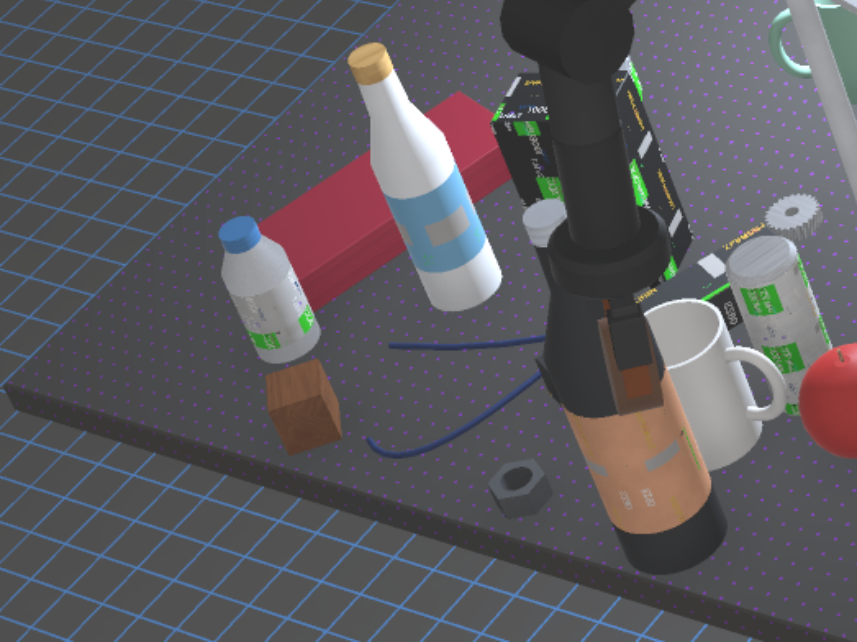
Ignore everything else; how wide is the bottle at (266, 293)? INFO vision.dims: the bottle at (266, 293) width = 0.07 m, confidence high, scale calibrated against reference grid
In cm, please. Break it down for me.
Actual size ≈ 7.0 cm (given)
No estimate is needed, so the answer is 7.0 cm.
